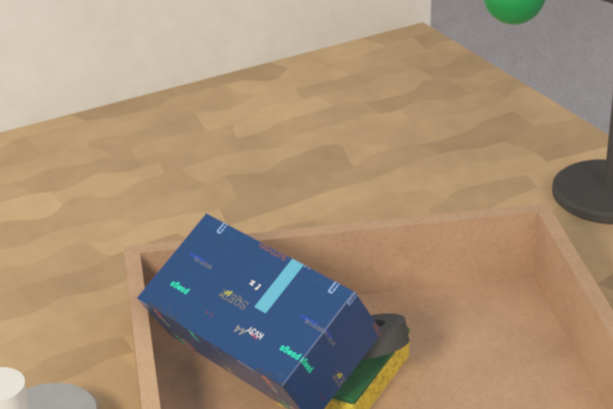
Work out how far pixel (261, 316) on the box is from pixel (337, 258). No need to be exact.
Taking depth into account, pixel (261, 316) on the box and pixel (337, 258) are 0.2 m apart.
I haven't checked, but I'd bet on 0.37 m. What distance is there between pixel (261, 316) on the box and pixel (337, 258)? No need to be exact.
The straight-line distance between pixel (261, 316) on the box and pixel (337, 258) is 0.2 m.
